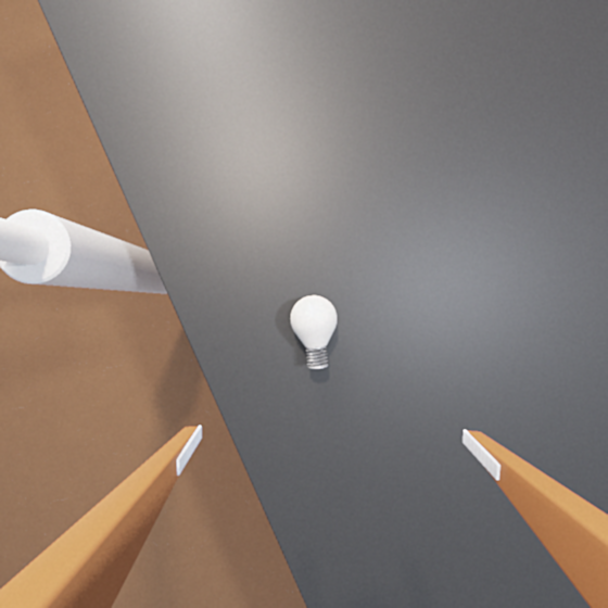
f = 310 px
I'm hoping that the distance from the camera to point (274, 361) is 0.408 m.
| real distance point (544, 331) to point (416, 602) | 0.404 m |
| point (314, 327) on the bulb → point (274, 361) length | 0.088 m |
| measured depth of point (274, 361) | 0.412 m |
